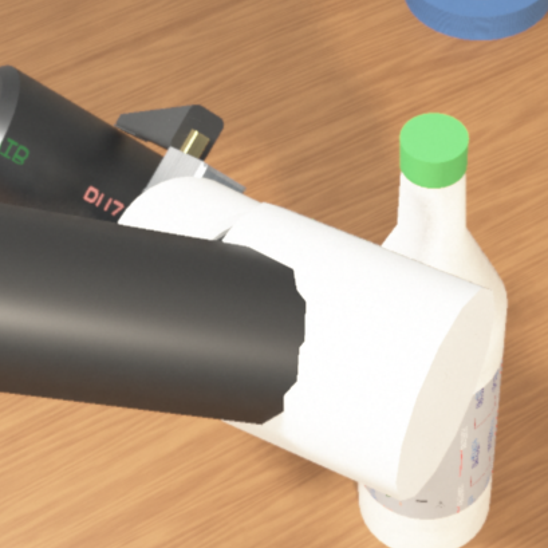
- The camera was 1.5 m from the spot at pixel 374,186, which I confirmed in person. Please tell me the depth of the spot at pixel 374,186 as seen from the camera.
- 1.5 m
